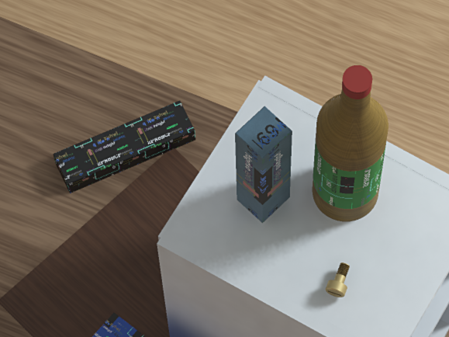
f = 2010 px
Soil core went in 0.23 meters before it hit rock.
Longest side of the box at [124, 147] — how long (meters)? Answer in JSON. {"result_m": 0.19}
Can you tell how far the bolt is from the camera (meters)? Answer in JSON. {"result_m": 2.24}
